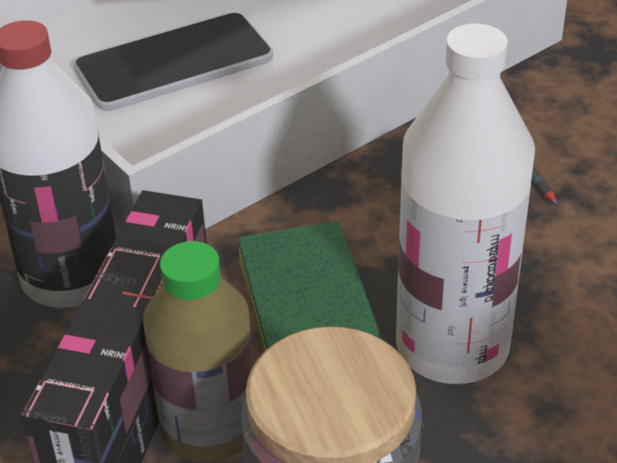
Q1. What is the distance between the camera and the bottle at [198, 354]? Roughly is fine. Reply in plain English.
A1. Roughly 66 centimetres.

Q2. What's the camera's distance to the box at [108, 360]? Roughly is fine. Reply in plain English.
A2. The box at [108, 360] sits about 66 centimetres away.

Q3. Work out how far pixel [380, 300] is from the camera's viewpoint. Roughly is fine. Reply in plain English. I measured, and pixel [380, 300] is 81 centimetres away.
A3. The camera is 81 centimetres from pixel [380, 300].

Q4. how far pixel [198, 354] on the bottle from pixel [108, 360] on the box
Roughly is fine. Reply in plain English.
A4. It comes to 5 centimetres.

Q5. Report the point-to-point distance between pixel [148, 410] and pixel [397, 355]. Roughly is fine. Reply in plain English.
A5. I get 17 centimetres.

